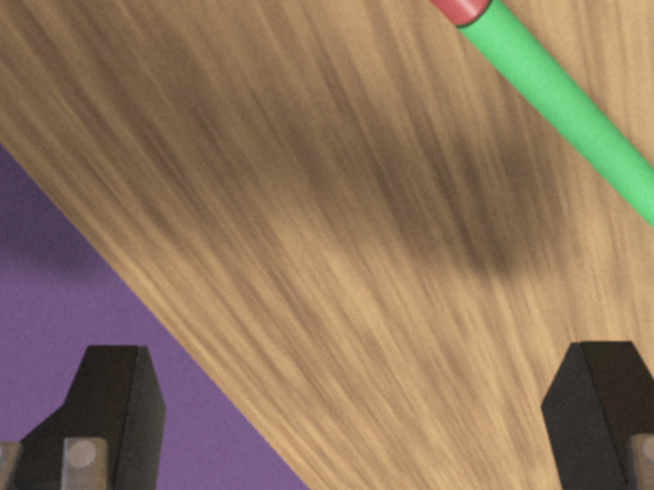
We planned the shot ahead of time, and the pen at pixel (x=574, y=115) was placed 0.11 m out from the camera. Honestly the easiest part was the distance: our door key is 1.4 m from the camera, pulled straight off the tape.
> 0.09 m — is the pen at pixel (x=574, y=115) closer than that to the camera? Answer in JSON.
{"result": false}
